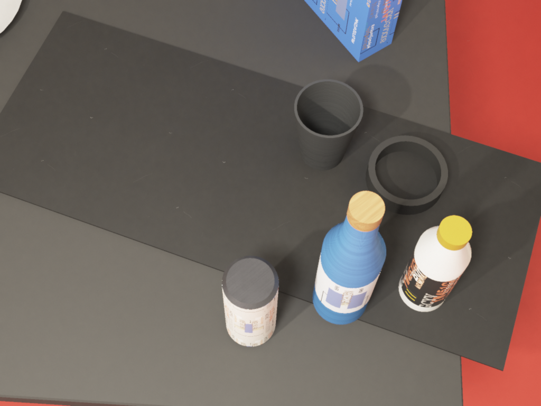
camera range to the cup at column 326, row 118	93 cm.
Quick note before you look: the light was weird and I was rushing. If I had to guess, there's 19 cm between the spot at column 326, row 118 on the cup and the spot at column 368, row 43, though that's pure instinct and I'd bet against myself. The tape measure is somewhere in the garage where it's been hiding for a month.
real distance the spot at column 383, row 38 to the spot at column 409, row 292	34 cm.
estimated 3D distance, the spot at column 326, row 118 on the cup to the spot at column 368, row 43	12.4 cm.
